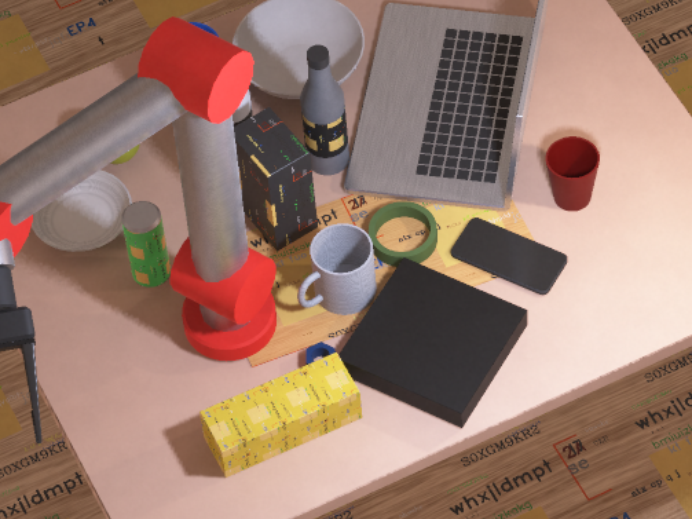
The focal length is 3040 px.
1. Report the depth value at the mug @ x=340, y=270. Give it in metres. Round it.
4.1
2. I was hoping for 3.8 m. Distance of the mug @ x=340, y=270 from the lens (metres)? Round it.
4.1
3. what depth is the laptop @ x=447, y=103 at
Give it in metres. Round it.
4.3
